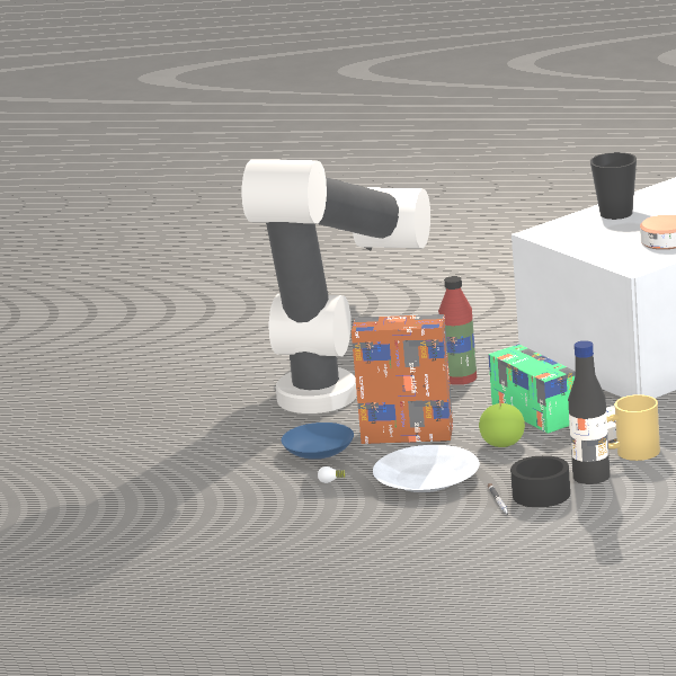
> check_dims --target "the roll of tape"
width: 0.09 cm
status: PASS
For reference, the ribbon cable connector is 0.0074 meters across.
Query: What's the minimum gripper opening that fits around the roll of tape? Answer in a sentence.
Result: That 0.09 cm doesn't fit this picture. I'd estimate 0.09 meters.
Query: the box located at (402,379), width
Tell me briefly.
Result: roughly 0.15 meters
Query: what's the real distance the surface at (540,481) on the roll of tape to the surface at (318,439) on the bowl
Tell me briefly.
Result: Somewhere around 0.48 meters.
